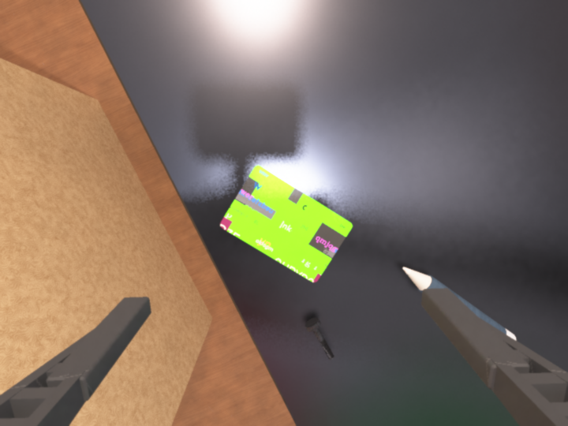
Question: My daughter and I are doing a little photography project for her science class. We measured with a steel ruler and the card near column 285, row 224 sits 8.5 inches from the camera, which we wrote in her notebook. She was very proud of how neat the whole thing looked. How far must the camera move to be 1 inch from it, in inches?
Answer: 7.5 inches

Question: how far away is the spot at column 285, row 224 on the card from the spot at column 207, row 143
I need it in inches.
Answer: 2.9 inches

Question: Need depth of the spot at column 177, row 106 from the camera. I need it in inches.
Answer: 8 inches

